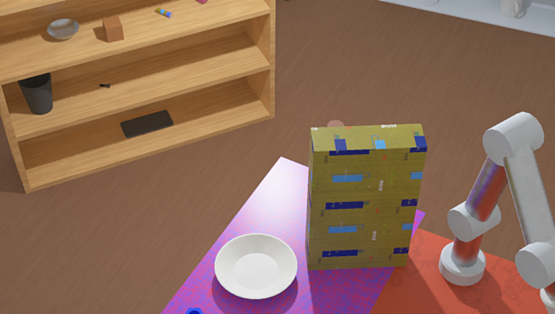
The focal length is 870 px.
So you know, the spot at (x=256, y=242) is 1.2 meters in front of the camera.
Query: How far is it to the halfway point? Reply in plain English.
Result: That comes to 0.6 meters.
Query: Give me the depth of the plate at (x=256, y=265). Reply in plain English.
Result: Relative to the camera, the plate at (x=256, y=265) sits at a depth of 1.2 meters.
